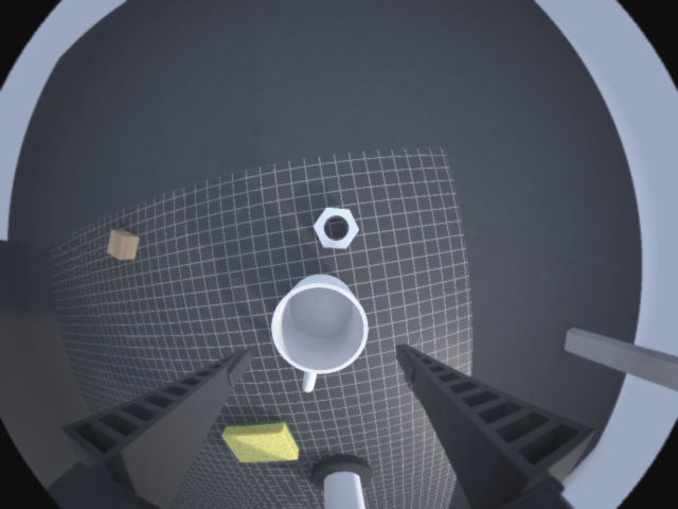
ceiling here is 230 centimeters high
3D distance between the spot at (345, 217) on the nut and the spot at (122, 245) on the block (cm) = 27.7
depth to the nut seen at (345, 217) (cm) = 22.7
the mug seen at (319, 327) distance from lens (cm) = 24.1
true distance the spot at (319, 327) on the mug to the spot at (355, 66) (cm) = 135
